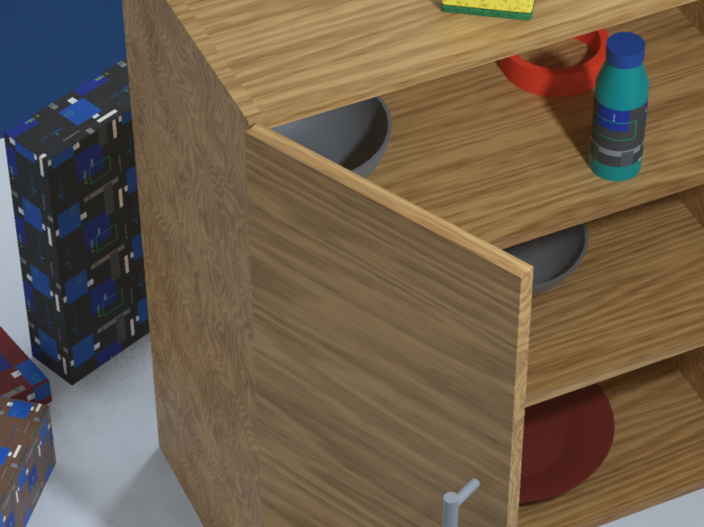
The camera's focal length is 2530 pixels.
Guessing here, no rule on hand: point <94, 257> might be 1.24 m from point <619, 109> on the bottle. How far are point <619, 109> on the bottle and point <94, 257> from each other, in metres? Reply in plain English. roughly 0.59 m
